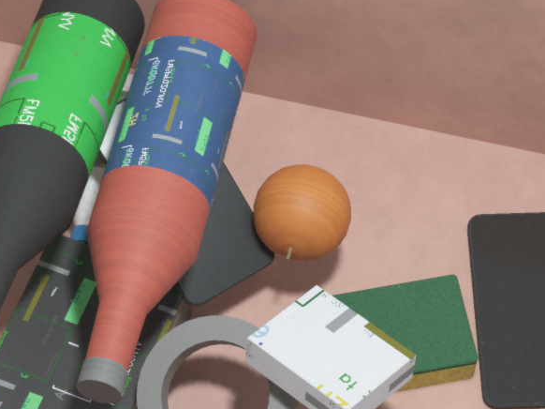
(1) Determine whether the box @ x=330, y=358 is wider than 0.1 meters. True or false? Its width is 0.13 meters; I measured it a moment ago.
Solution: True.
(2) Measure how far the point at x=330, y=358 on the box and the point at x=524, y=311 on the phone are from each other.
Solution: About 0.3 meters.
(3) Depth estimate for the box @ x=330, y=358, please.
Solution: About 1.94 meters.
